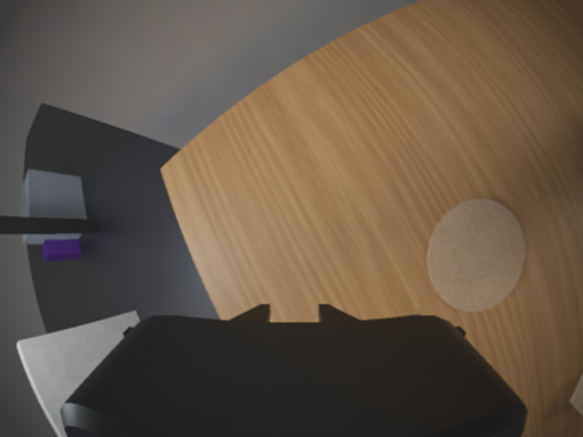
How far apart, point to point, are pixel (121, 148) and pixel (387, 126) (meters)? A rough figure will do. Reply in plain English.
Approximately 1.73 m.
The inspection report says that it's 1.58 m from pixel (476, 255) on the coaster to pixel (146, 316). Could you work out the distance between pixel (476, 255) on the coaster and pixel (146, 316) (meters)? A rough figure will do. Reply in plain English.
It comes to 1.58 m.
